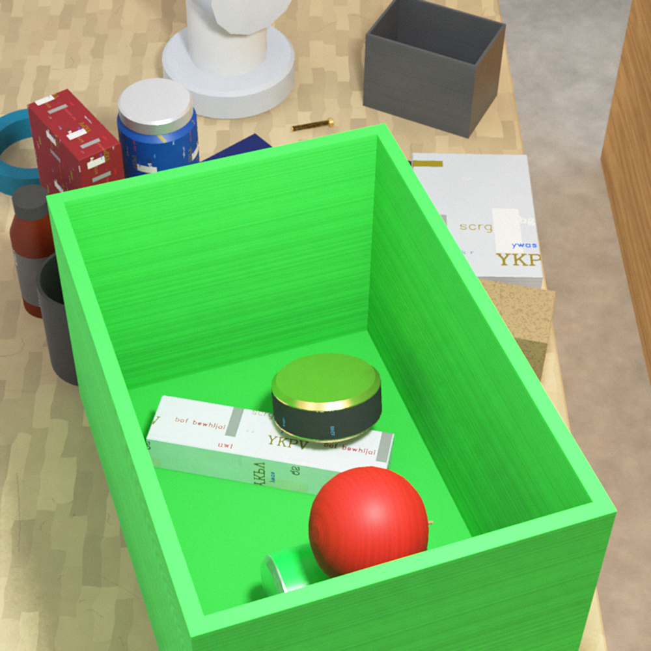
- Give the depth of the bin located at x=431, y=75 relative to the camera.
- Looks like 138.9 cm.
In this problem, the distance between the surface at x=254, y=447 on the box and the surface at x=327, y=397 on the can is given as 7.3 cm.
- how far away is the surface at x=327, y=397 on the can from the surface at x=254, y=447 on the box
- Straight line: 7.3 cm.
